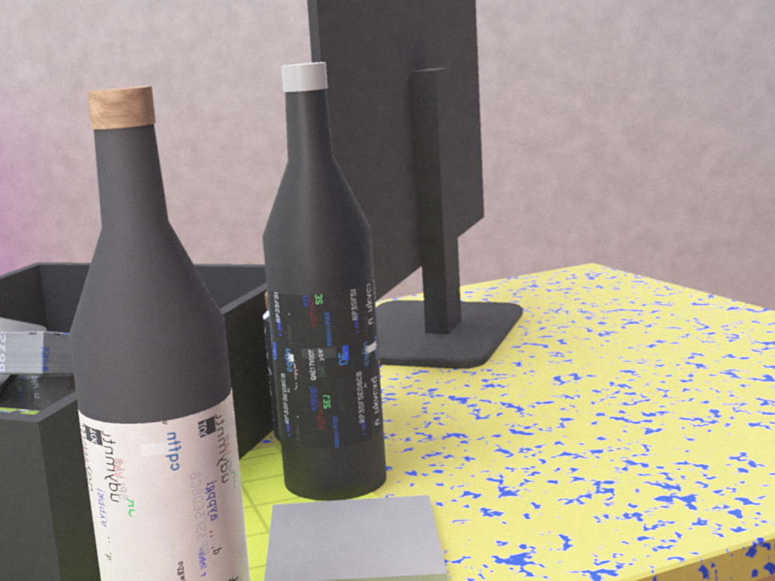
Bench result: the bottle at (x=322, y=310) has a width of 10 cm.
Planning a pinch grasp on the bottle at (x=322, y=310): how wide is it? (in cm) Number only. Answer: 10
